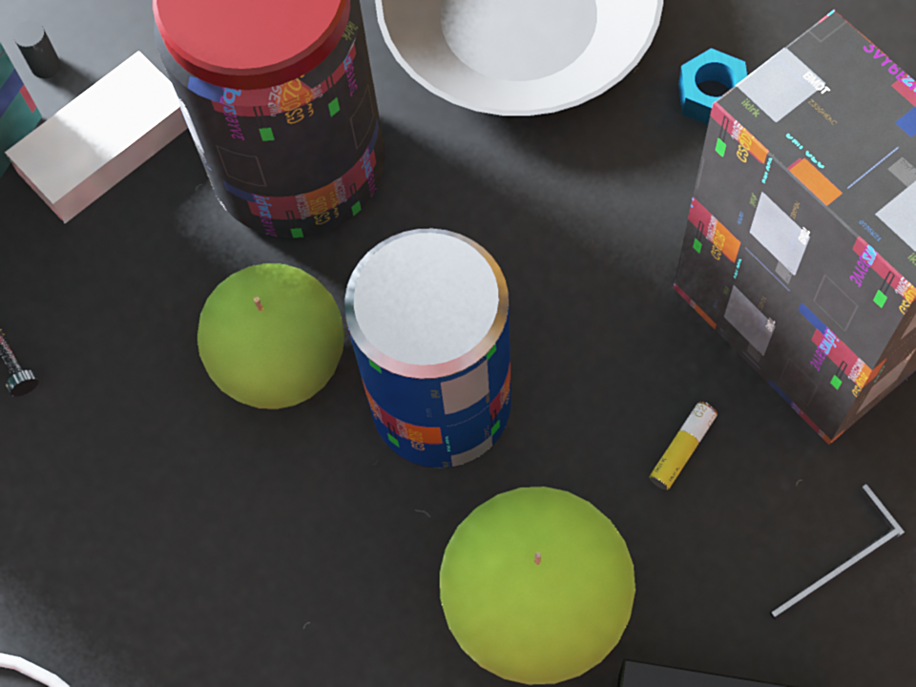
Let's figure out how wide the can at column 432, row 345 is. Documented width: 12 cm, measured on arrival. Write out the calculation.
Real size: about 12.0 cm (from the question)
There's nothing to calculate: the width is 12.0 cm.
